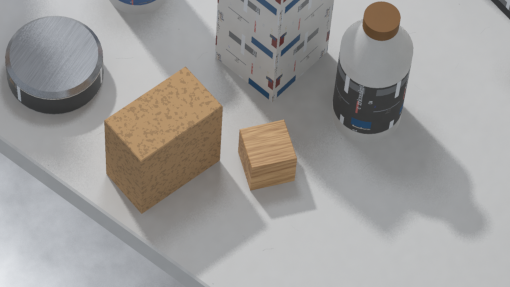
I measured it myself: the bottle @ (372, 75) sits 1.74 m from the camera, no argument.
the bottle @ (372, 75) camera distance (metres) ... 1.74
